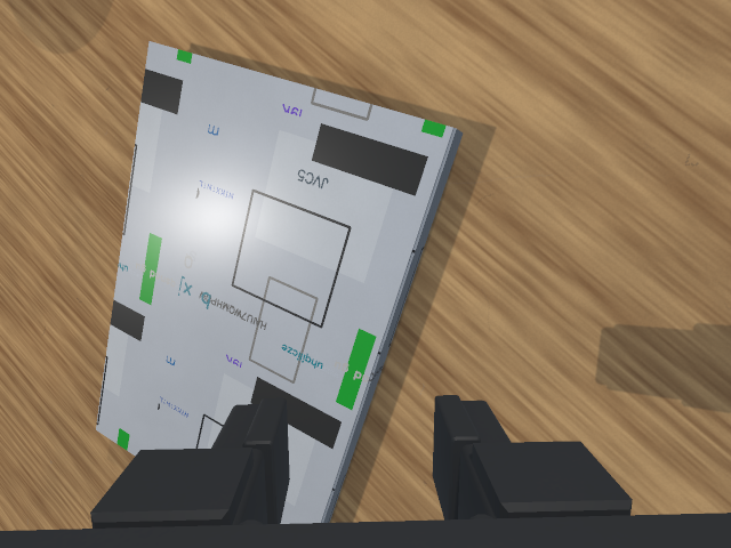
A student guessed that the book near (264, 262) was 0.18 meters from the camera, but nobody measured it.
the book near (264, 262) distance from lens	0.202 meters
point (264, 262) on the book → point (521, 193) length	0.112 meters
